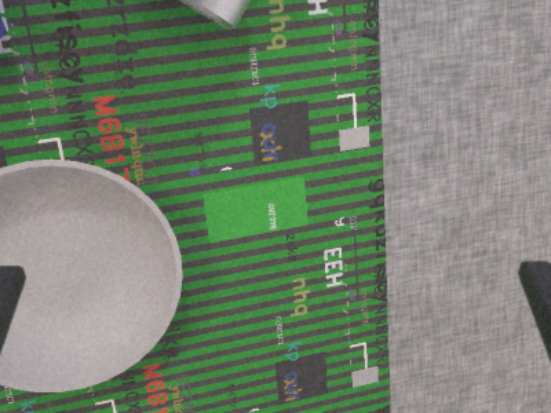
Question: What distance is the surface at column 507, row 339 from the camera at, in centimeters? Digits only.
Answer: 134.2

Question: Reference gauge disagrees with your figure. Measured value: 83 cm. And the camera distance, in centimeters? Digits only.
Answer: 83

